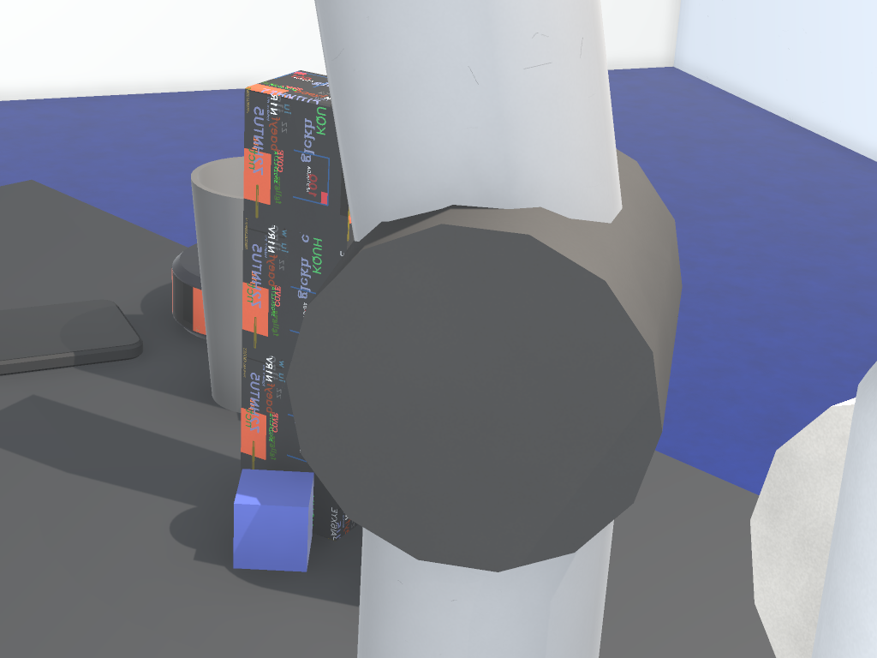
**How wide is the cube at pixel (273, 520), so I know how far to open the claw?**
31 mm

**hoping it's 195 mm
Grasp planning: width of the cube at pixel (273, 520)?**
31 mm

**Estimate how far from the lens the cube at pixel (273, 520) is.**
660 mm

